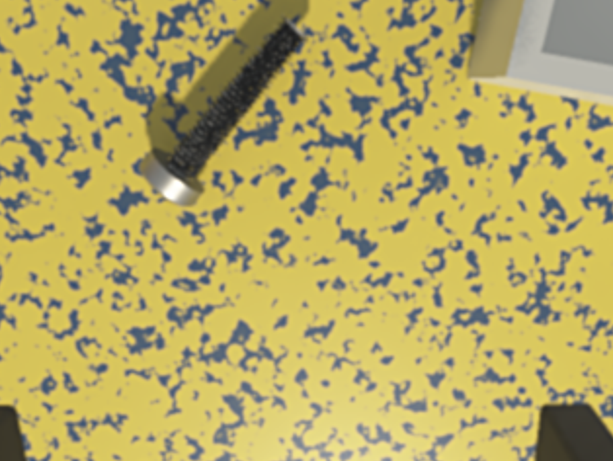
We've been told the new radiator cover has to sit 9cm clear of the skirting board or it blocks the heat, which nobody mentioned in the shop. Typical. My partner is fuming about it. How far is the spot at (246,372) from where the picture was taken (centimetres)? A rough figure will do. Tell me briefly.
About 22cm from the camera.
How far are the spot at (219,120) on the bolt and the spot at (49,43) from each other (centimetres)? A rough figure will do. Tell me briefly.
Just about 6cm.
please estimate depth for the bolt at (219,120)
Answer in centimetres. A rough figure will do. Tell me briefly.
19cm, roughly.
